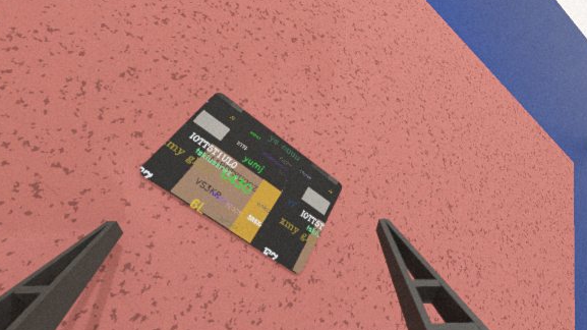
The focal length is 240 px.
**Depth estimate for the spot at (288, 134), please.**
About 134mm

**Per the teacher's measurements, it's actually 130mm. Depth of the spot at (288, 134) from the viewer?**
130mm

